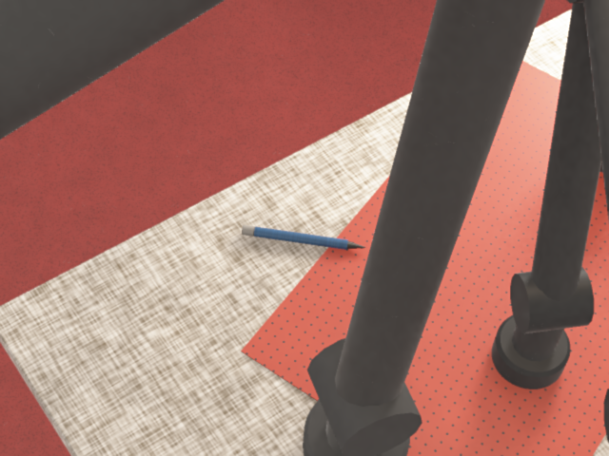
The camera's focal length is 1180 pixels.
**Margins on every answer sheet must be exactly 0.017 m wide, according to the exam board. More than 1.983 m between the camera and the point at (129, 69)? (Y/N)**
Y.

